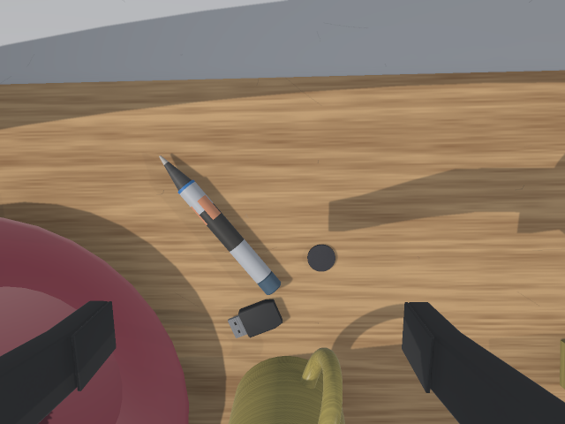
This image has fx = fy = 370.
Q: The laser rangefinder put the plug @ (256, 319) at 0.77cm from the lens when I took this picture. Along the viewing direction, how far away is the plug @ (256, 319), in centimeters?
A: That 0.77cm doesn't fit this picture. I'd estimate 25.1cm.
